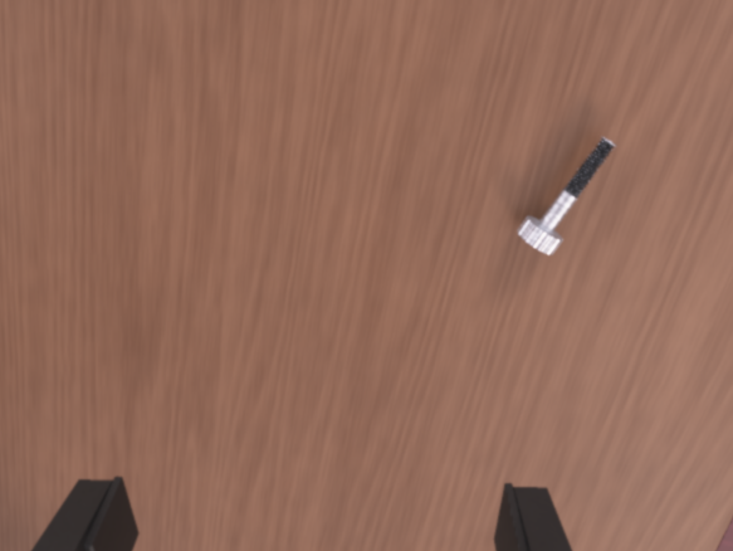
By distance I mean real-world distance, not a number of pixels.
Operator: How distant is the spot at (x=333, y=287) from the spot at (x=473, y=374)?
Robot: 0.064 m
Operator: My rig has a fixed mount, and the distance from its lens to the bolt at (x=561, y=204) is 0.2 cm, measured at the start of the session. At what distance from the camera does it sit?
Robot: Roughly 0.195 m. The 0.2 cm figure must have the wrong number or unit.
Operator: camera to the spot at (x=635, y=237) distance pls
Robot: 0.205 m
